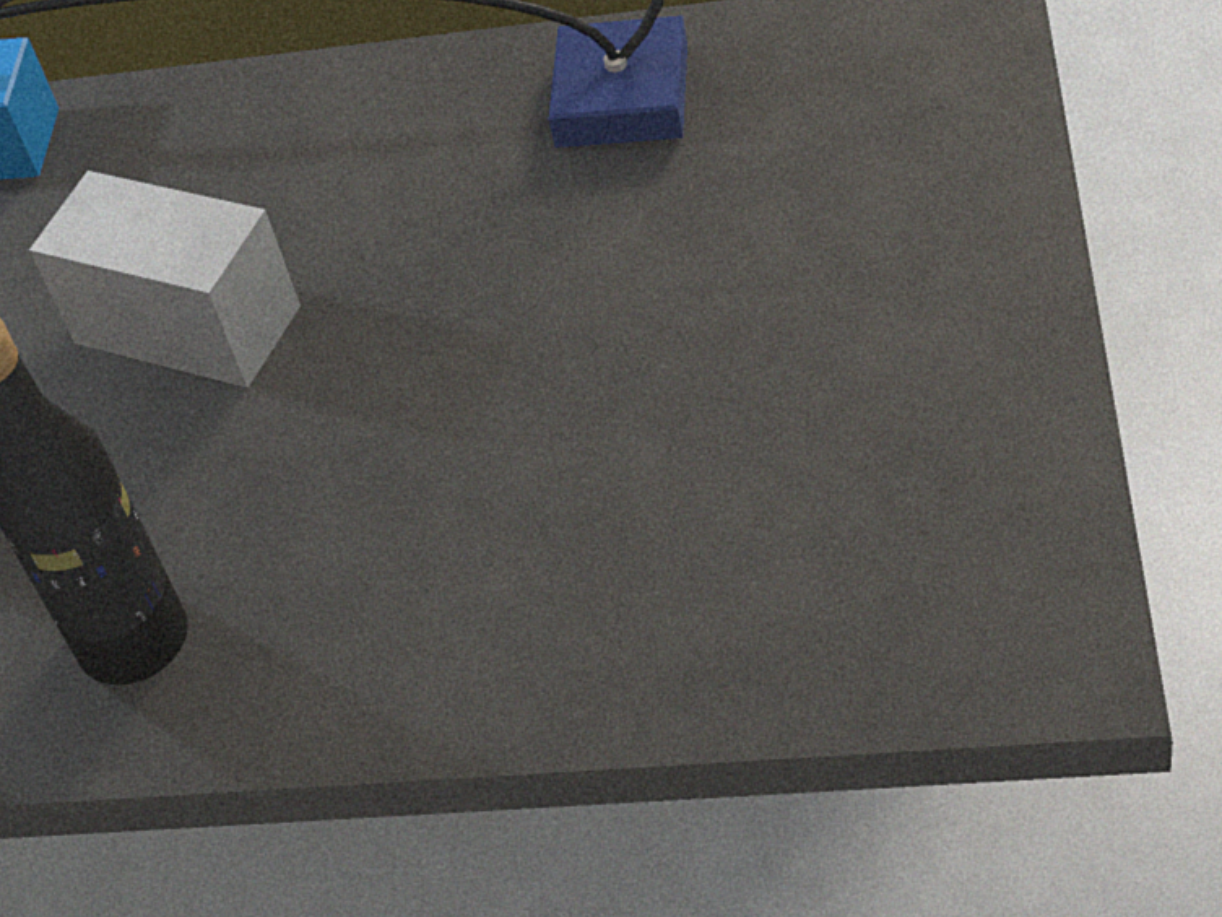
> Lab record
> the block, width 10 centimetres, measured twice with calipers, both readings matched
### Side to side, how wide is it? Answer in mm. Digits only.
100

